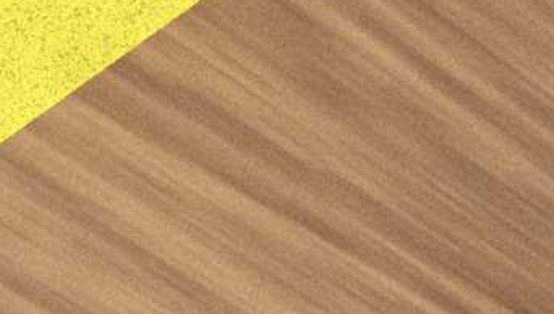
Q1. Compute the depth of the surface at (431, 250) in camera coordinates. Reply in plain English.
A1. Estimated at 374 millimetres.

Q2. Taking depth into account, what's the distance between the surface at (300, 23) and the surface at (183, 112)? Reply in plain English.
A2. The distance is about 45 millimetres.

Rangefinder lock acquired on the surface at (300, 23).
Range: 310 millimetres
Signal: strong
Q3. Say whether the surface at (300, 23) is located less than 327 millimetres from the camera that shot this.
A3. yes

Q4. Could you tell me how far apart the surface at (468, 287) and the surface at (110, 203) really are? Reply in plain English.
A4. It comes to 114 millimetres.

